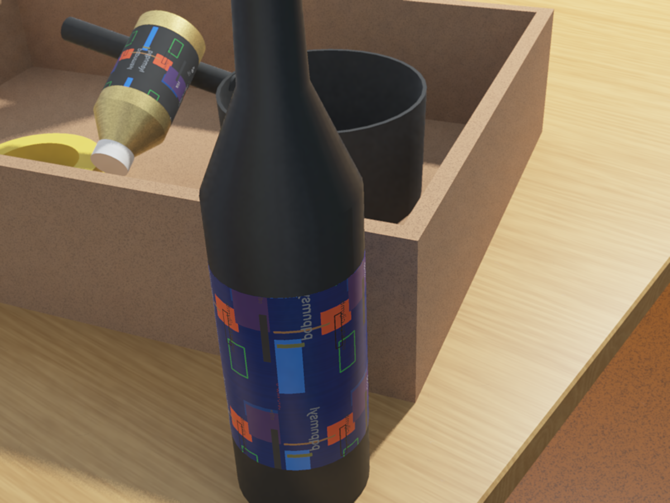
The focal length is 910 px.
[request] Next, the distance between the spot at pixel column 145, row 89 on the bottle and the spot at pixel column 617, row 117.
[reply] about 466mm
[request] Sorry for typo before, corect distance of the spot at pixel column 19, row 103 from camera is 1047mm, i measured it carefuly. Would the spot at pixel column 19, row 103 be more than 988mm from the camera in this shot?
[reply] yep
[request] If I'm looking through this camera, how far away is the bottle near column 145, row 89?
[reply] about 748mm
